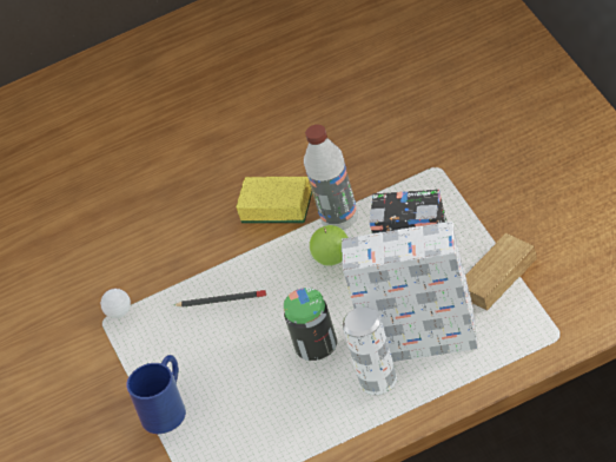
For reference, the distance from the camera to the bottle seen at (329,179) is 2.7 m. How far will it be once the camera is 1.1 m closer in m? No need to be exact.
1.6
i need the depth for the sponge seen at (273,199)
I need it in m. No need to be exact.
2.8
